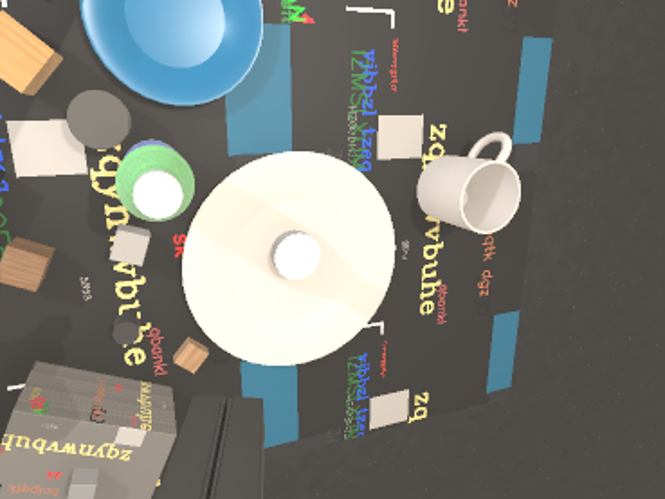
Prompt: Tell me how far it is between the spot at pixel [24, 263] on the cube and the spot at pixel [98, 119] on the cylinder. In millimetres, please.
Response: 143

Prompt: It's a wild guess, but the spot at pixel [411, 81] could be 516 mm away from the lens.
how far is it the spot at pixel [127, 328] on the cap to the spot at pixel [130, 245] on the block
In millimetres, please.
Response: 87

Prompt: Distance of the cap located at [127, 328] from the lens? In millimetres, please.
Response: 435

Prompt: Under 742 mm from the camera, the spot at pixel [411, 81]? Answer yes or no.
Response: yes

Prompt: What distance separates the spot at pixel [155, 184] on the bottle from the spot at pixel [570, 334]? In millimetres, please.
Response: 2134

